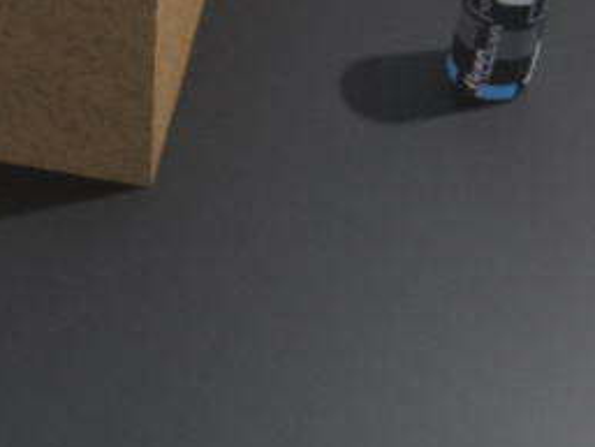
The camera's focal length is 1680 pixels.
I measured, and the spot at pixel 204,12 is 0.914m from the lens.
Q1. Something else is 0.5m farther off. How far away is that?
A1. 1.414m

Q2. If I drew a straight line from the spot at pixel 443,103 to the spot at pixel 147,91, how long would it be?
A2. About 0.18m

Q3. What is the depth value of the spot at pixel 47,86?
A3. About 0.787m

